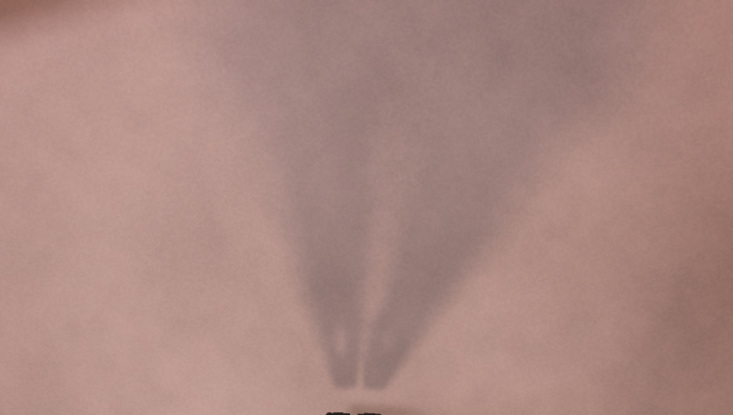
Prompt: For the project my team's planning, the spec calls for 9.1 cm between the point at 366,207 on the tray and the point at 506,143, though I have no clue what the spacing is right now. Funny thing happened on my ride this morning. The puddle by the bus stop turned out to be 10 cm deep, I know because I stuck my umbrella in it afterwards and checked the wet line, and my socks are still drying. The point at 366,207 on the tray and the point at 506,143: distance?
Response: roughly 4 cm

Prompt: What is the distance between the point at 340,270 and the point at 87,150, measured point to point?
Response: roughly 7.3 cm

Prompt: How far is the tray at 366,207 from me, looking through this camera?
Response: roughly 15.4 cm

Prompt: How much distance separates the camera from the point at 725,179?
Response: roughly 15.1 cm

